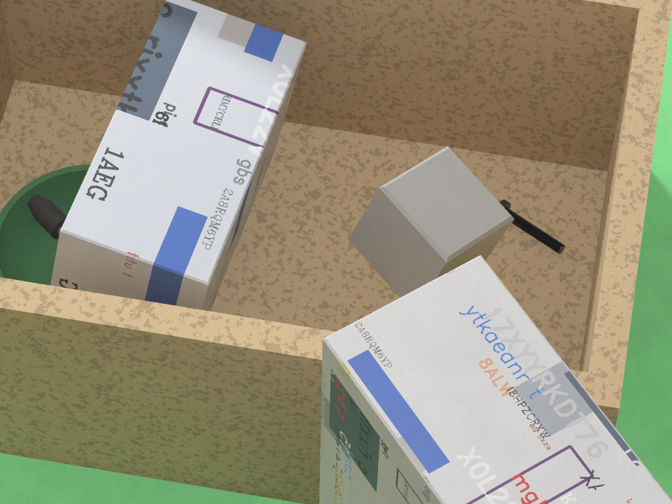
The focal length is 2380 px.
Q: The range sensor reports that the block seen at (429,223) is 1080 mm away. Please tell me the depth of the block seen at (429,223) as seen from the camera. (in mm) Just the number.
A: 1080
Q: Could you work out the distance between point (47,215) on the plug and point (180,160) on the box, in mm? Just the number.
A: 119
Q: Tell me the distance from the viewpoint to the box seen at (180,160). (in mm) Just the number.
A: 1105
